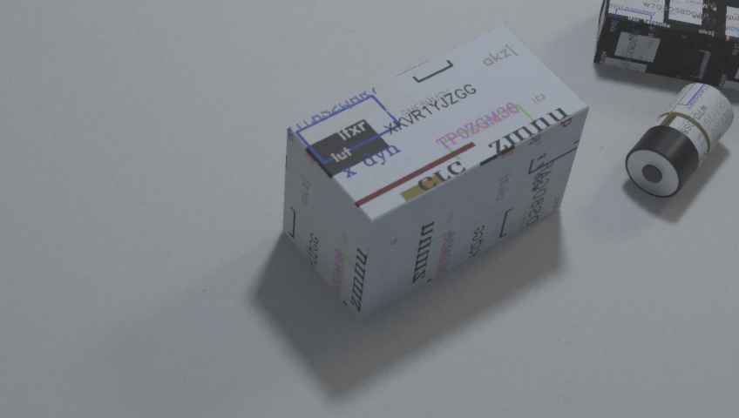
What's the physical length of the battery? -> 6.9 cm
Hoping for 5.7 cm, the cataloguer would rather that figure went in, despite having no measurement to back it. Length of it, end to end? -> 6.9 cm
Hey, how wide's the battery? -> 3.2 cm
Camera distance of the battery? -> 72.8 cm
